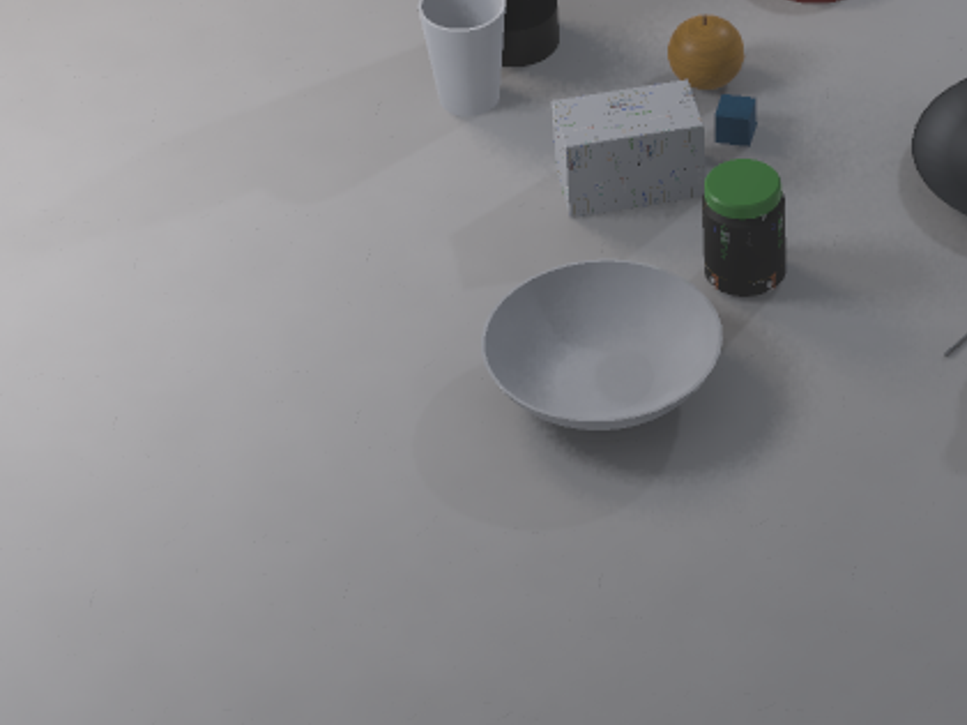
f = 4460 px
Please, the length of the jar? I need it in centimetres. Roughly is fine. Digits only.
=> 11
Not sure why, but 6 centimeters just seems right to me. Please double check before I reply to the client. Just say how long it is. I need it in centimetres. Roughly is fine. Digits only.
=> 11
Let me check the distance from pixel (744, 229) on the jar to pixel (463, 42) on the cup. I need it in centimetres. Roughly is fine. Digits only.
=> 33
